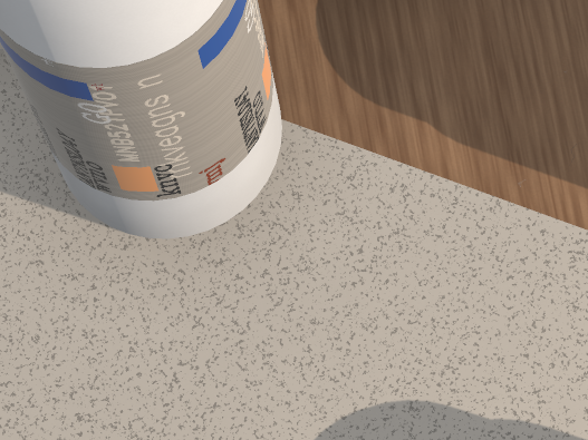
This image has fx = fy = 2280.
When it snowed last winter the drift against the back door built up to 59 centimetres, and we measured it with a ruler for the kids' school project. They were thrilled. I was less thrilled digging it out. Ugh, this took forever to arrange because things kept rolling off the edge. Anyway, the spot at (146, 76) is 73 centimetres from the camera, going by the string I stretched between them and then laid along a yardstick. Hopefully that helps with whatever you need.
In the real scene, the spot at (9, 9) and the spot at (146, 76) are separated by 5.4 centimetres, point to point.
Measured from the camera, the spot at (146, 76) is 73 centimetres away.
